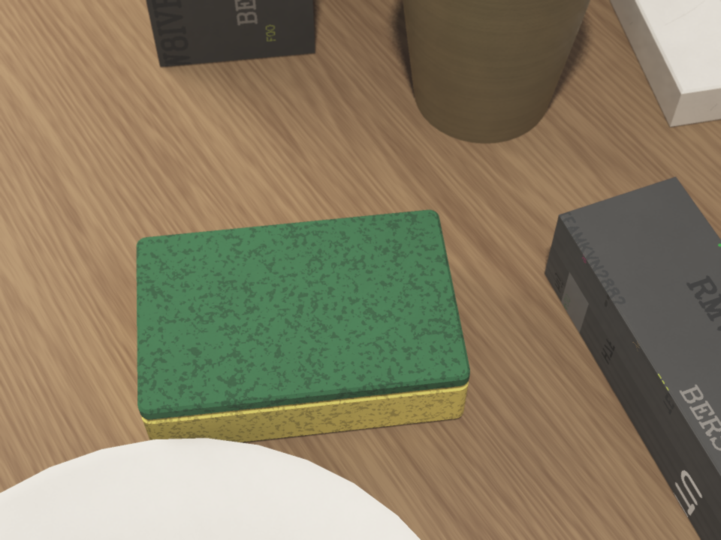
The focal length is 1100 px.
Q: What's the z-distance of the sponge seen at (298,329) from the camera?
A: Approximately 36.1 cm.
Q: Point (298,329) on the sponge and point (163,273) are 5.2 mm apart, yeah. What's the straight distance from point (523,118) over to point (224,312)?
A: About 15 cm, straight-line.
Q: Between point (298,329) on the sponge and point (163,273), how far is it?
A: About 5.2 cm, going by the photo. Is 5.2 mm a typo?
